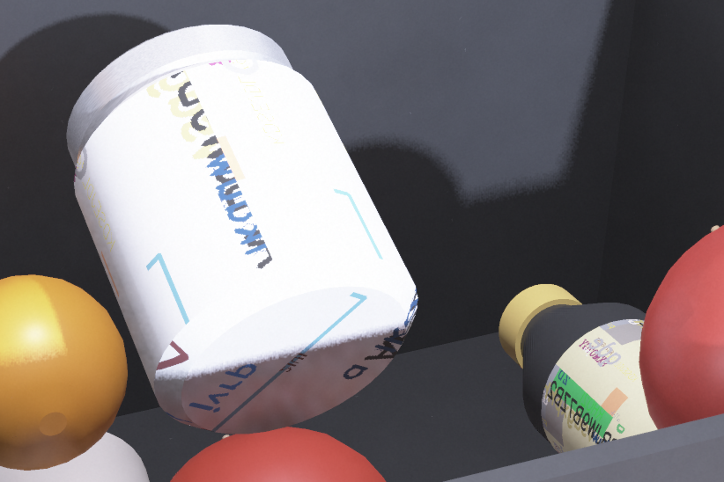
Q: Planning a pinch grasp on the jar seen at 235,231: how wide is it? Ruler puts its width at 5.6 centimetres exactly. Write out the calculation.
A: Actual size = 5.6 cm, as given
So the width is 5.6 cm.
